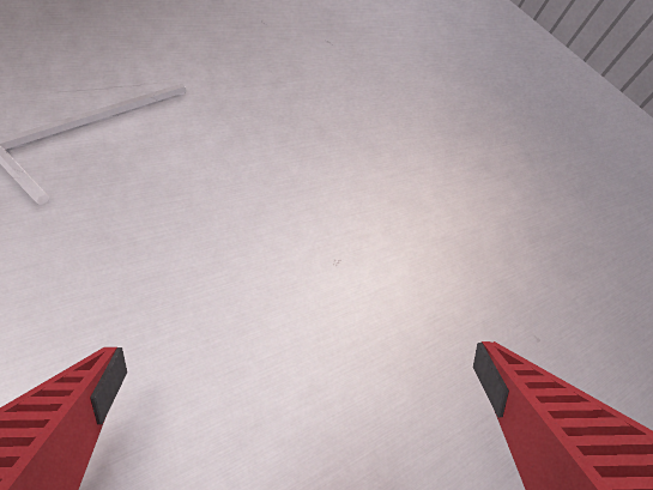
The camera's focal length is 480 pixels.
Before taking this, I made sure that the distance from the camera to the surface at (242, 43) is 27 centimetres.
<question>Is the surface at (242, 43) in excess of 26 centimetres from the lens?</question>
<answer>Yep.</answer>
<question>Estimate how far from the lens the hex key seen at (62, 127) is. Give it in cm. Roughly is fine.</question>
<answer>19 centimetres.</answer>
